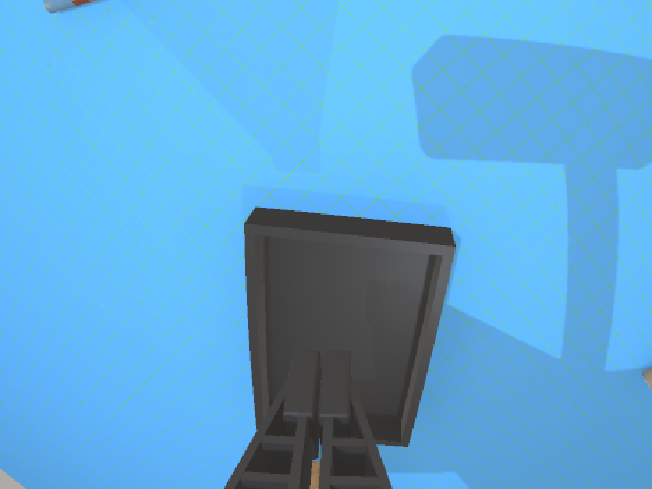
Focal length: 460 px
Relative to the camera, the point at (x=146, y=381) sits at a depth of 245 millimetres.
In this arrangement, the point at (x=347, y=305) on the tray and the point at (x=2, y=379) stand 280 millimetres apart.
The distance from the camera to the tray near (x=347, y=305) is 199 millimetres.
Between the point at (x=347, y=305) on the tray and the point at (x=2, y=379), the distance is 280 millimetres.
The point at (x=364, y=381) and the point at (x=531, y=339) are 85 millimetres apart.
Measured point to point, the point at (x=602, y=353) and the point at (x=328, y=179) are 164 millimetres apart.
